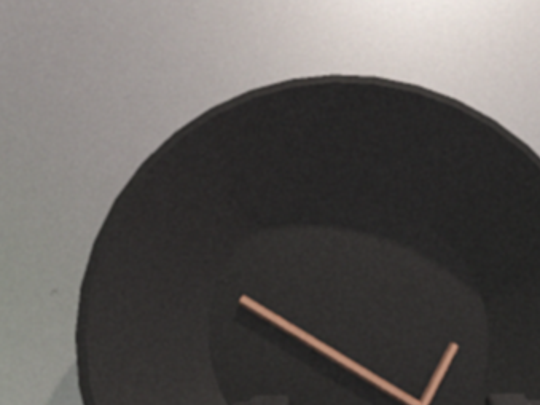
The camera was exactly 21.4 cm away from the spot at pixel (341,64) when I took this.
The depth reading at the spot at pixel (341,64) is 21.4 cm.
